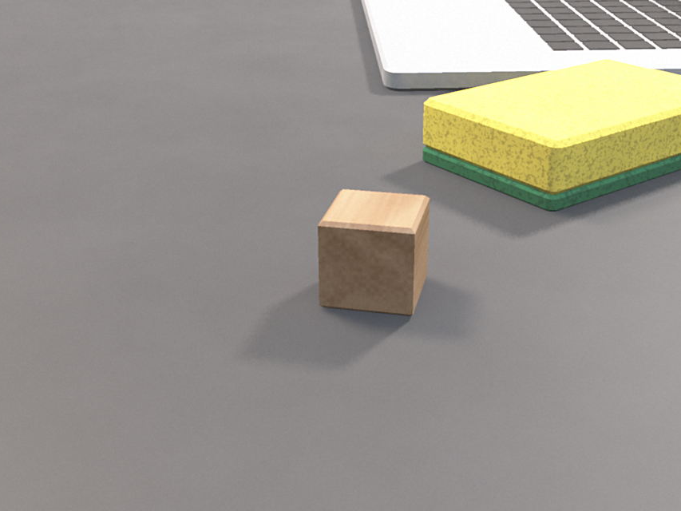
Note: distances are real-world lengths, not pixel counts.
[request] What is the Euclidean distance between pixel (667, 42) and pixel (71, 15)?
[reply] 0.392 m
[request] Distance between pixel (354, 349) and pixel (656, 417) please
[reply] 0.078 m
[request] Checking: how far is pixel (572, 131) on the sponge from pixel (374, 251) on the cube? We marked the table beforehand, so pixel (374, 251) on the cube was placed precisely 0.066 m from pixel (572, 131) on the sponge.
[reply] 0.066 m
